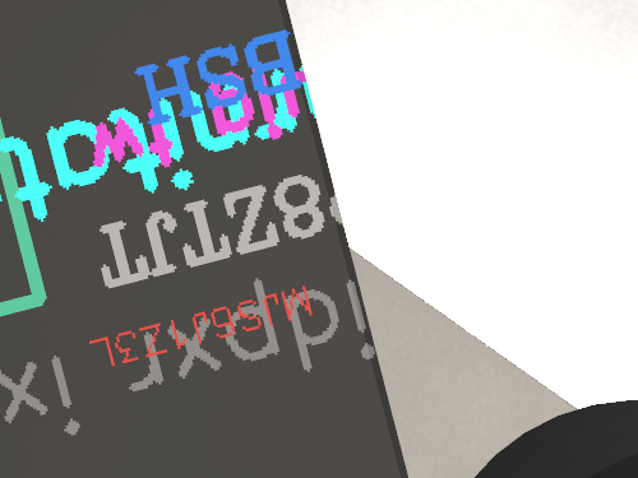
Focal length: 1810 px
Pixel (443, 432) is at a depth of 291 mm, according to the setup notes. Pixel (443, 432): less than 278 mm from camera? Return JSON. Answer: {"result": false}
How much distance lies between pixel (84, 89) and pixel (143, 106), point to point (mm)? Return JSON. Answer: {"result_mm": 7}
